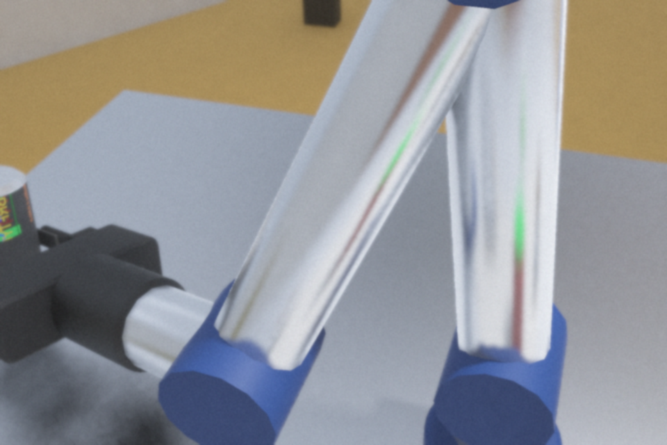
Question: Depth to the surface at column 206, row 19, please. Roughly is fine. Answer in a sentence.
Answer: The depth is 335 cm.

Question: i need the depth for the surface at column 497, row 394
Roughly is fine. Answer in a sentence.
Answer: I'd estimate 38 cm.

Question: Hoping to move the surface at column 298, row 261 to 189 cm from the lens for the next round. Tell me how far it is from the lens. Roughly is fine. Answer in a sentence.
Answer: That's 32 cm.

